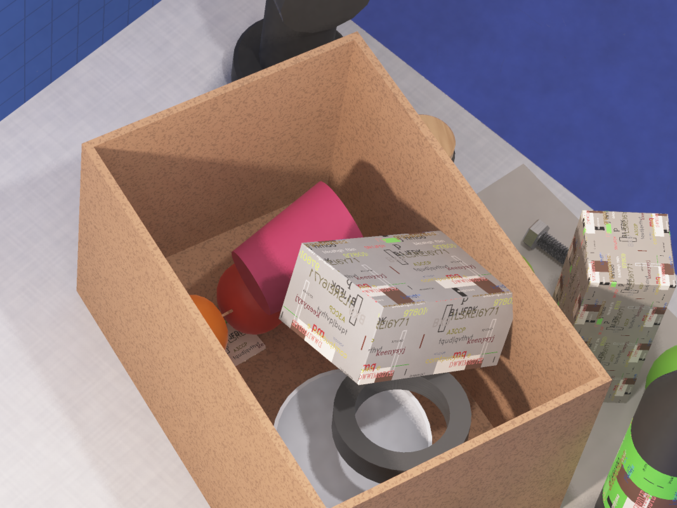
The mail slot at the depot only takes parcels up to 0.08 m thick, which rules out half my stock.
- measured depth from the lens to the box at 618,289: 1.93 m
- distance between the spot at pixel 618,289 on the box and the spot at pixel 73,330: 0.48 m
